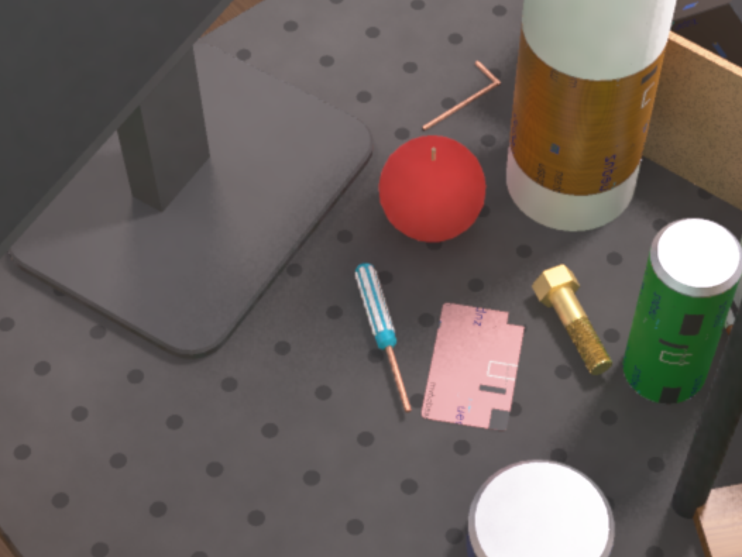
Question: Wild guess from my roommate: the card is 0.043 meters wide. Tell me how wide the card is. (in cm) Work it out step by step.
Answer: Depth ~ 102.8 cm
Endpoints: (432, 359), (515, 373)
Span in pixels = sqrt((515 - 432)**2 + (373 - 359)**2) = 84 px
Focal length ~ 1620 px
Physical span = depth * span in pixels / focal length = 102.8 * 84 / 1620 = 5.3 cm
